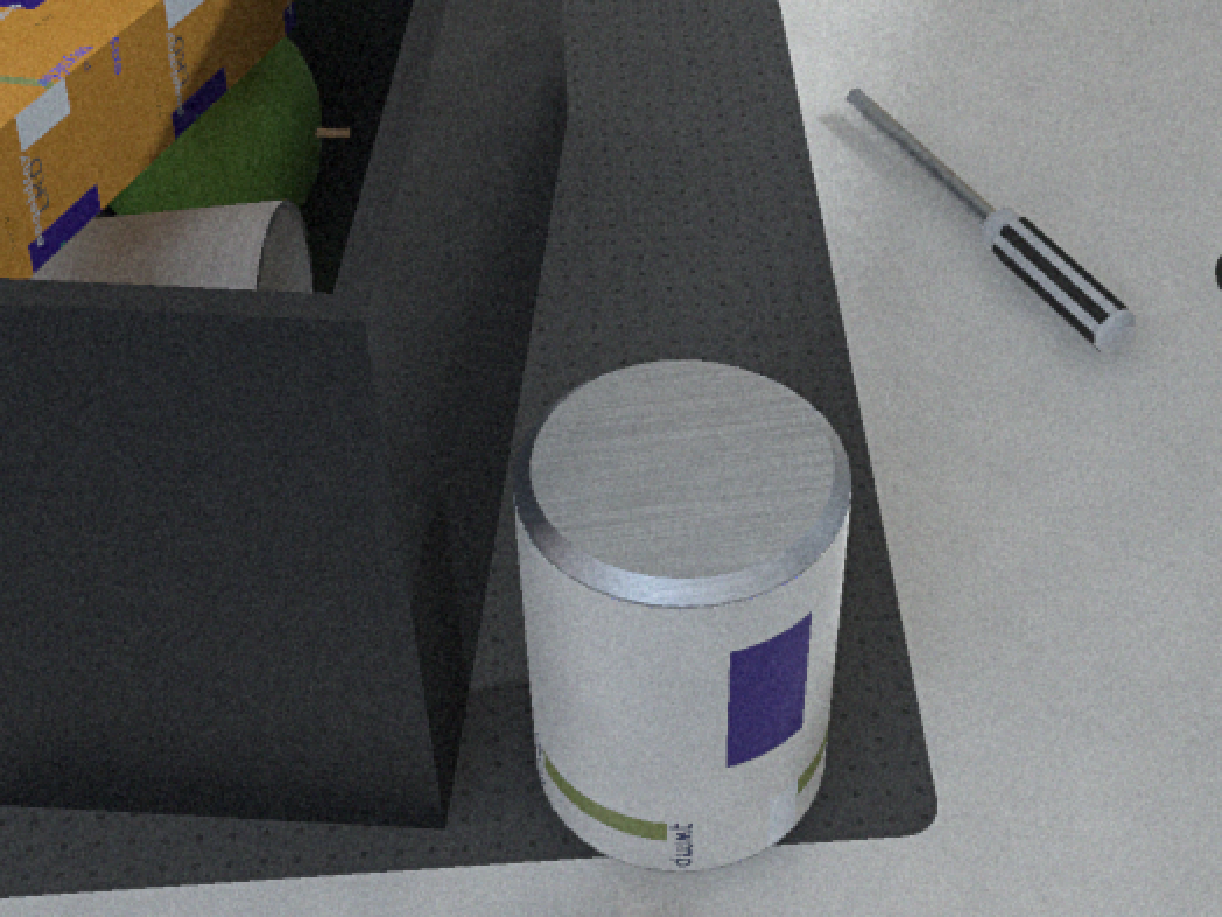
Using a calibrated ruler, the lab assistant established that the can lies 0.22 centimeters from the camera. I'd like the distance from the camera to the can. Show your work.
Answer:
0.22 centimeters can't be right, so I'll go by the picture.
Physical size ≈ 7.0 cm
Edge pixels: (525, 616), (838, 616)
Apparent size = 838 - 525 = 313 px
Focal length ≈ 1950 px
Distance = focal length × physical size / apparent size = 1950 × 7.0 / 313 = 43.6 cm
